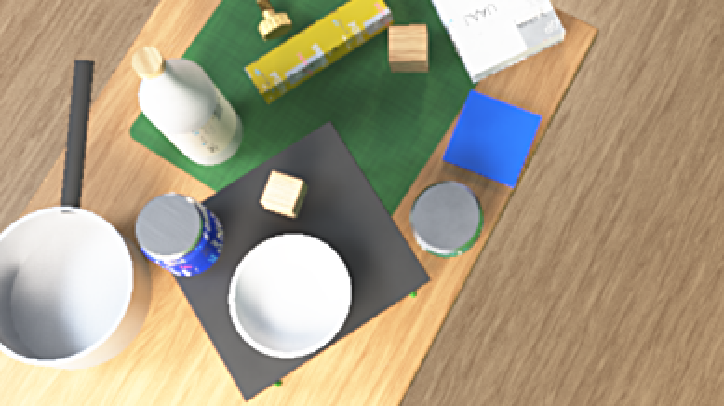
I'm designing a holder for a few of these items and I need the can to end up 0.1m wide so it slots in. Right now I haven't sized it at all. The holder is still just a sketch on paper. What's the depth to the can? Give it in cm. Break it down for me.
Actual size ≈ 8.4 cm
Edge pixels: (410, 218), (482, 218)
Size in pixels = 482 - 410 = 72 px
Focal length ≈ 1390 px
Distance = focal length * actual size / size in pixels = 1390 * 8.4 / 72 = 162.2 cm
